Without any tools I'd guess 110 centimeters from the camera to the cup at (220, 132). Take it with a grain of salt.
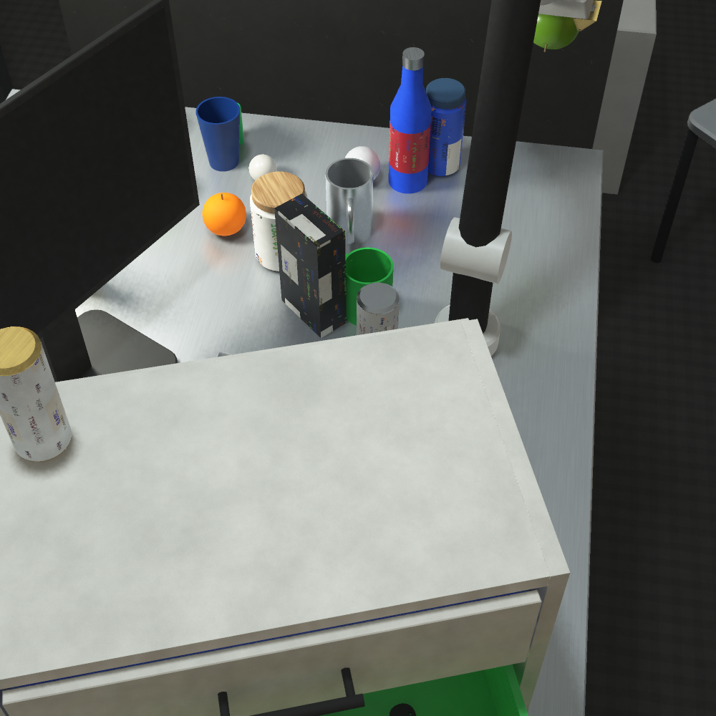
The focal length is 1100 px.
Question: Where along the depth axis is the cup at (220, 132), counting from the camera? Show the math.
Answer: True span ≈ 11.2 cm
Edge pixels: (217, 97), (217, 170)
Span in the image = 170 - 97 = 73 px
Depth = focal length × true span / span in the image = 1100 × 11.2 / 73 = 168.8 cm
